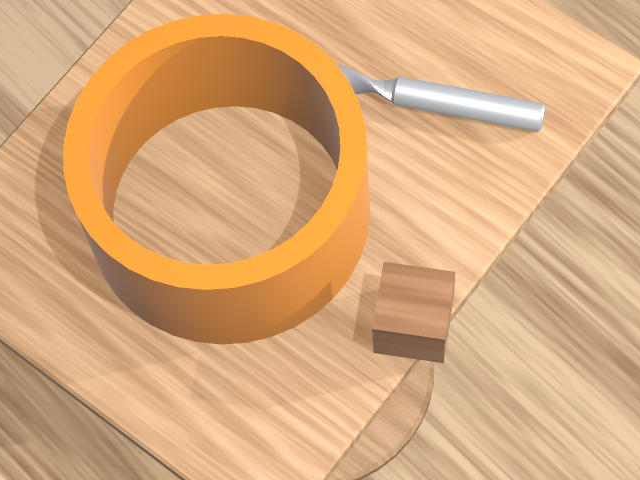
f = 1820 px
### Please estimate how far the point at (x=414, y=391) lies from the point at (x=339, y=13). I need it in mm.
221 mm

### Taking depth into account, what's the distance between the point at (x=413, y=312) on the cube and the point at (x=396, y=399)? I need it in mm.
236 mm

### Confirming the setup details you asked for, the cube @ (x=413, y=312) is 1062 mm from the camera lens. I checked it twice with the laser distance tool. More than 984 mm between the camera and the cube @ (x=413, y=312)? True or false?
True

